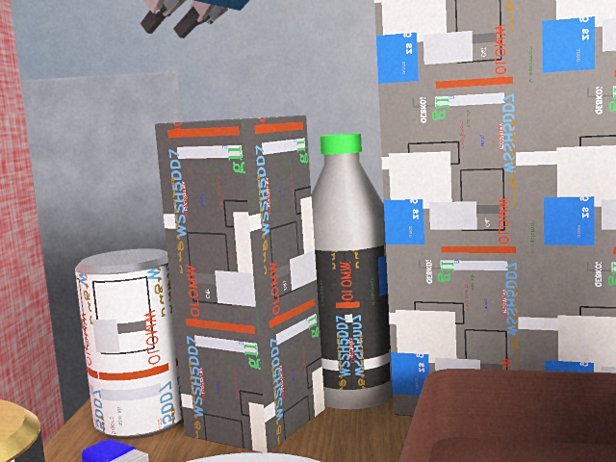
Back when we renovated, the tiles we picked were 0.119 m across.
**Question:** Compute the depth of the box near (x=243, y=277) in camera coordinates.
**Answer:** The box near (x=243, y=277) sits about 0.445 m away.

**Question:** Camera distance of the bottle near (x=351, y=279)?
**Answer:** Approximately 0.502 m.

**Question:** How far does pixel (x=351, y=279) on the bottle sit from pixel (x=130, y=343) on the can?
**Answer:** Estimated: 0.156 m.

